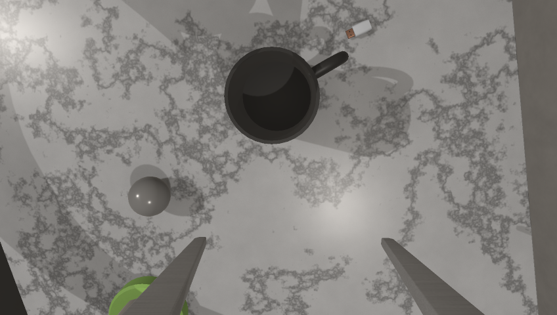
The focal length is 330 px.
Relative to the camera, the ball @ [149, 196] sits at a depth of 33.5 cm.
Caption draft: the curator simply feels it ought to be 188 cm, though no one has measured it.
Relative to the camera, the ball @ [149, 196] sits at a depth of 33.5 cm.
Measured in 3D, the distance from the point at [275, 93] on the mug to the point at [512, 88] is 24.5 cm.
